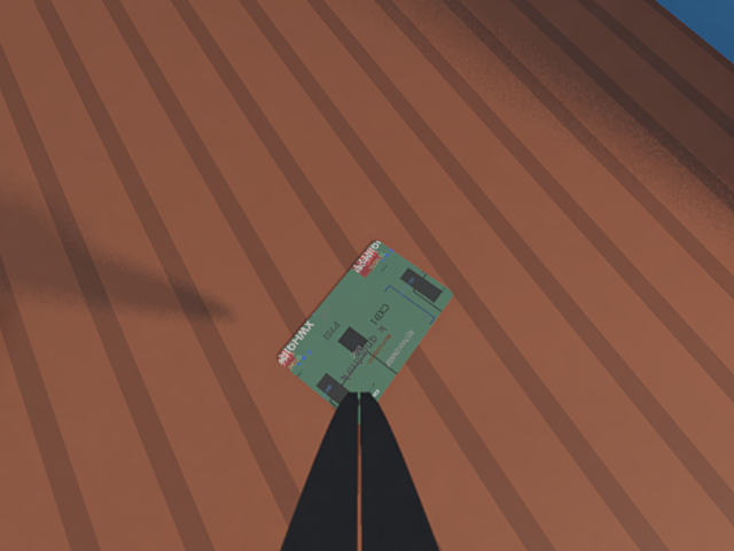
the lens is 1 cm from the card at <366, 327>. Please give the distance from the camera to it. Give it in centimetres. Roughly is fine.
It looks closer to 21 cm, so I'd double-check that 1 cm.

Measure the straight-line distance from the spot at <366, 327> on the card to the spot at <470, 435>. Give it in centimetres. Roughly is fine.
7 cm

